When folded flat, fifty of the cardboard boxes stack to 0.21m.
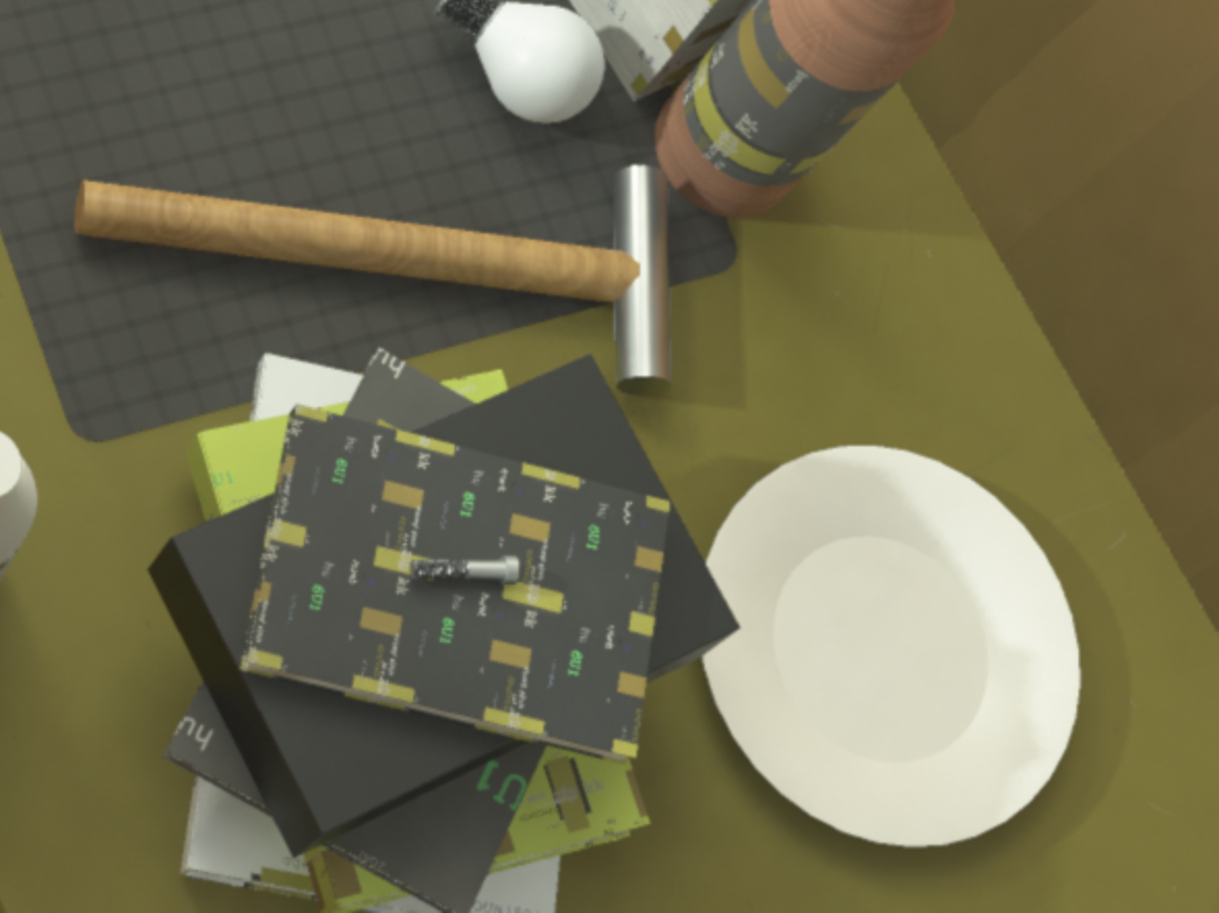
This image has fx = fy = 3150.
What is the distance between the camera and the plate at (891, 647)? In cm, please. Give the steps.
Real size: about 19.5 cm
Opposite edges: (742, 499), (1035, 792)
Size in pixels = sqrt((1035 - 742)^2 + (792 - 499)^2) = 414 px
Depth = focal length * real size / size in pixels = 3150 * 19.5 / 414 = 148.4 cm
